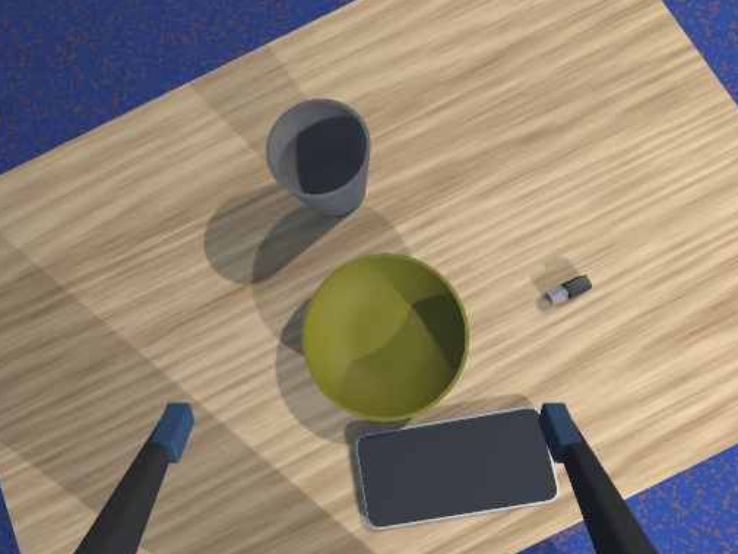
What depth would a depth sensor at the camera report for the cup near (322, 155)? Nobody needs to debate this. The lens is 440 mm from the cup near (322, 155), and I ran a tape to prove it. 440 mm
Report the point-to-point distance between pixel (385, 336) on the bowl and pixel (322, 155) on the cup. 169 mm
